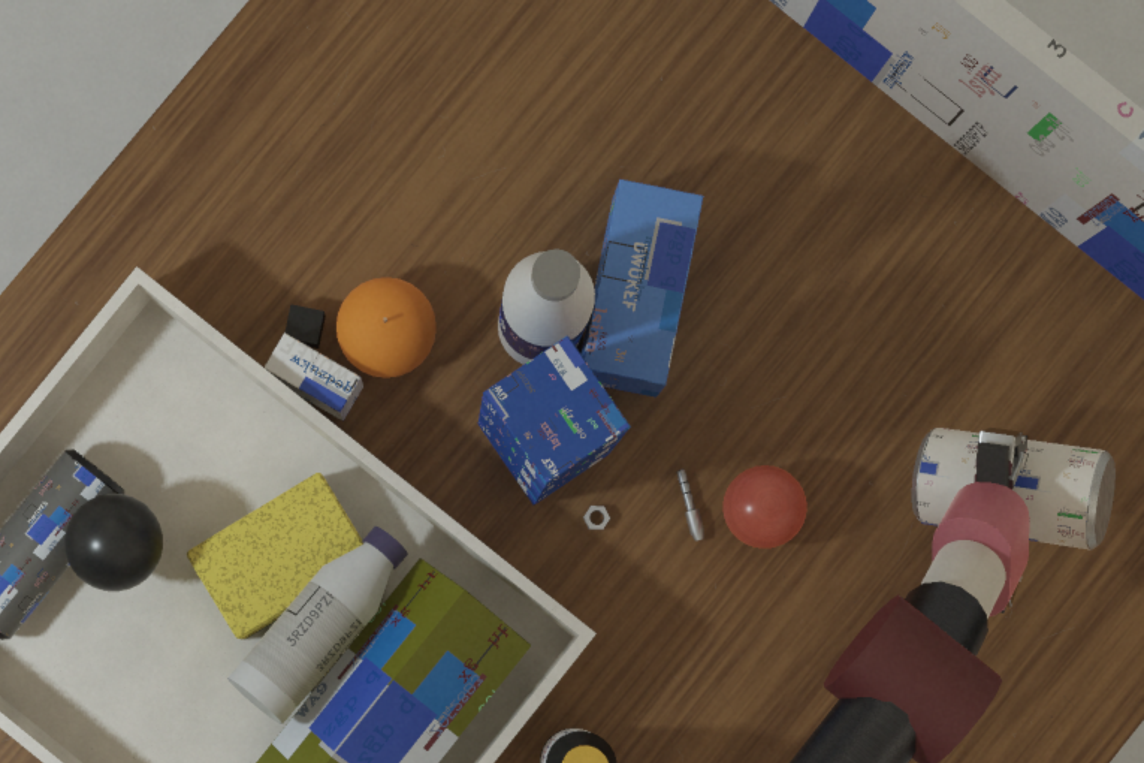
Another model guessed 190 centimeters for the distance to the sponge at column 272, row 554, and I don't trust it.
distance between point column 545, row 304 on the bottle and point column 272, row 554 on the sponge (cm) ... 28
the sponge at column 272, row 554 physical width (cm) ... 6
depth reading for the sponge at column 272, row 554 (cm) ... 170
